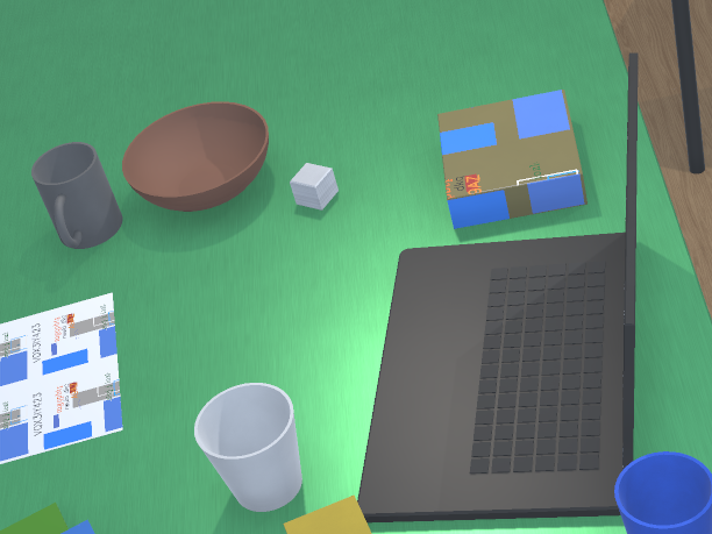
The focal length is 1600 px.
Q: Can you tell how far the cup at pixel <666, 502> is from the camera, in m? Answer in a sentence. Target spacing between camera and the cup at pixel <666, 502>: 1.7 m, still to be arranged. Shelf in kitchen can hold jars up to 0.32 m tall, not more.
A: The cup at pixel <666, 502> sits about 1.3 m away.
